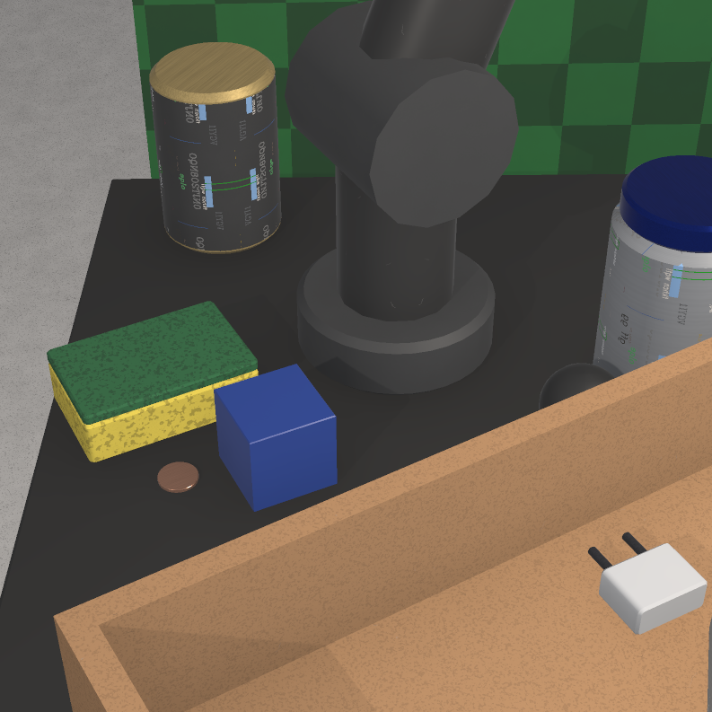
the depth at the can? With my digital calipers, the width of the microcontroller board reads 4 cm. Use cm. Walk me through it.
Actual size: about 7.2 cm
Endpoints: (156, 151), (277, 145)
Size in the image = sqrt((277 - 156)^2 + (151 - 145)^2) = 121 px
Focal length: about 1380 px
Distance = focal length * actual size / size in the image = 1380 * 7.2 / 121 = 82.1 cm
